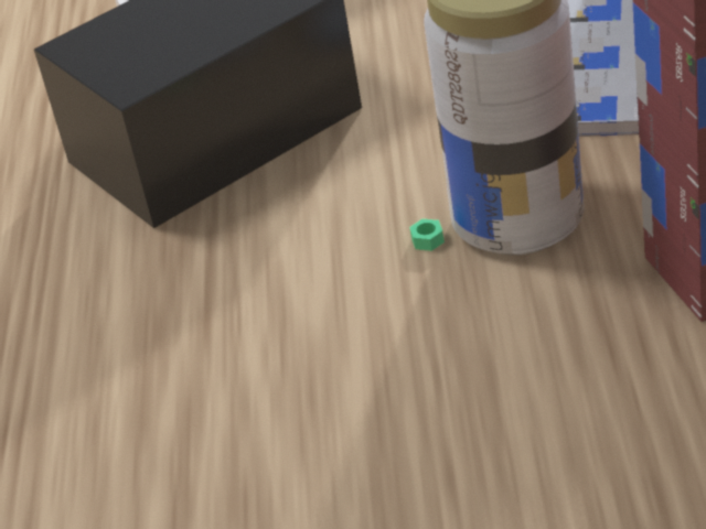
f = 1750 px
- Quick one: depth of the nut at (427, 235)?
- 919 mm
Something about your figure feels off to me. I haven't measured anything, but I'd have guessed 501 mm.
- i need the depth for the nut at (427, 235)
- 919 mm
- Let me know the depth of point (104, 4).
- 1169 mm
